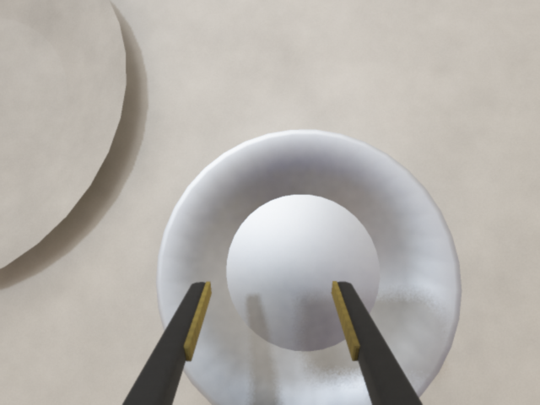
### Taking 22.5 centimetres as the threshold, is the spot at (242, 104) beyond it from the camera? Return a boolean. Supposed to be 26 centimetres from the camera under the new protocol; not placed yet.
False.

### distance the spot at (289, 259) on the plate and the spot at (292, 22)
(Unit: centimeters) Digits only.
16.2

